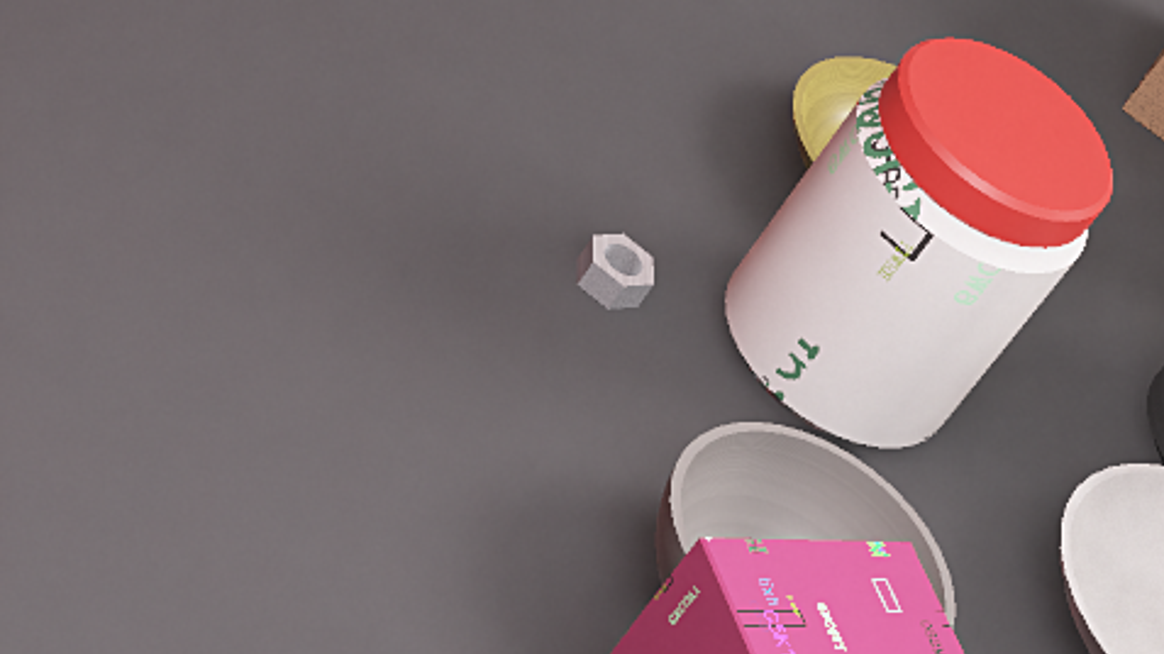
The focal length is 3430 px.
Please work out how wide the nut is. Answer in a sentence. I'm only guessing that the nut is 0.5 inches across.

Edge to edge, the nut spans 0.8 inches.

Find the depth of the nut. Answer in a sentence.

The depth of the nut is 38.1 inches.

